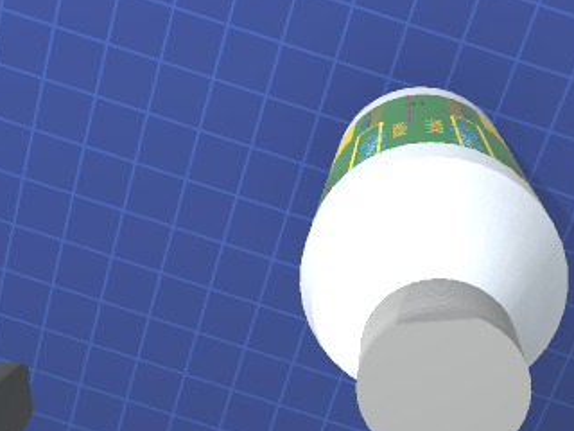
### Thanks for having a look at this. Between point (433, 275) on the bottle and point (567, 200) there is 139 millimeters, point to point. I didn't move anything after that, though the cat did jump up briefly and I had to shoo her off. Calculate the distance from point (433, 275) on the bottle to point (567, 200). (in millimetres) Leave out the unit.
139

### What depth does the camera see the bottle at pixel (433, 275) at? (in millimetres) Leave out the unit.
137

